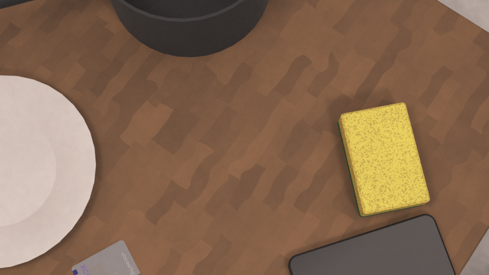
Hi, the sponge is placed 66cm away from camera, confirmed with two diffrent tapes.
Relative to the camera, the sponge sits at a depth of 66cm.
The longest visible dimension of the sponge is 10cm.
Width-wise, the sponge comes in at 7cm.
